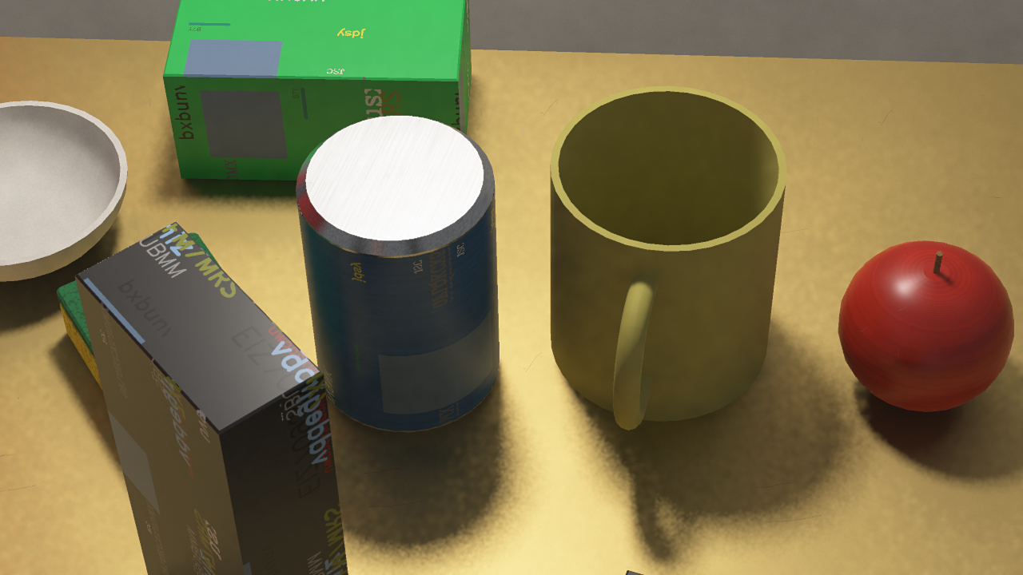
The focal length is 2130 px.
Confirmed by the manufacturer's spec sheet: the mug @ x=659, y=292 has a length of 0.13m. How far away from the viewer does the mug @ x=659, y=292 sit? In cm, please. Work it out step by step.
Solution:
Physical span ~ 13.0 cm (from the question)
Opposite edges: (668, 86), (668, 420)
Span in the image = 420 - 86 = 334 px
Distance = focal length * physical span / span in the image = 2130 * 13.0 / 334 = 82.9 cm
